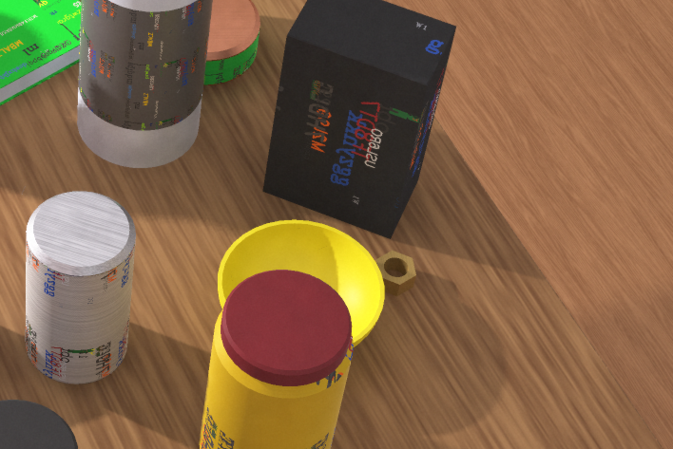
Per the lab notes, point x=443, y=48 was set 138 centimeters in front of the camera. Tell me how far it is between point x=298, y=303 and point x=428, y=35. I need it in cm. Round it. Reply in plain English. 26 centimeters
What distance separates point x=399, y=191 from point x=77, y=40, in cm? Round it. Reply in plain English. 31 centimeters
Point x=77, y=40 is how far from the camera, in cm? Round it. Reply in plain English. The camera is 156 centimeters from point x=77, y=40.
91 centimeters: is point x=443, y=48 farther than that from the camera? Yes
